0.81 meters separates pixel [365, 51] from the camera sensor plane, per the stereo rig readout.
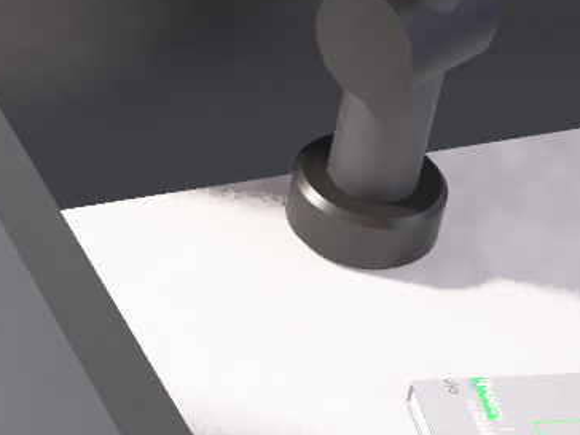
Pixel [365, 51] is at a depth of 0.81 meters.
